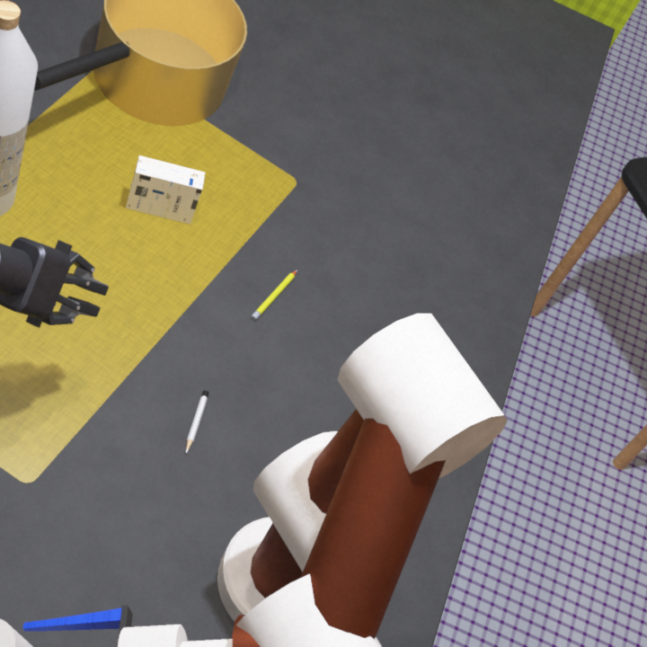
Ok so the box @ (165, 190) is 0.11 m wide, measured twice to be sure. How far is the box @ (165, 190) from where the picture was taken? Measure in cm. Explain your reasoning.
Physical size ≈ 11.0 cm (from the question)
Endpoints: (132, 182), (199, 198)
Size in the image = √((199 - 132)² + (198 - 182)²) = 69 px
Focal length ≈ 1320 px
Distance from the camera = focal length × physical size / size in the image = 1320 × 11.0 / 69 = 210.4 cm
